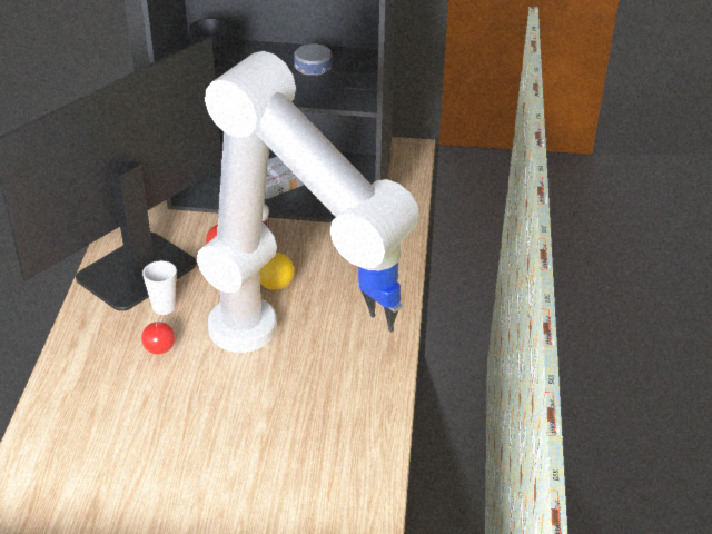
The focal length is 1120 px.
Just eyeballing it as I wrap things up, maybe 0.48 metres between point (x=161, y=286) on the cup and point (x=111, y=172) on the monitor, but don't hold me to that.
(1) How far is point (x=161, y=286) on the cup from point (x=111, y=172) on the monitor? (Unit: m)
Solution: 0.25 m
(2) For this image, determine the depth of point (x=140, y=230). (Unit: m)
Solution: 2.32 m
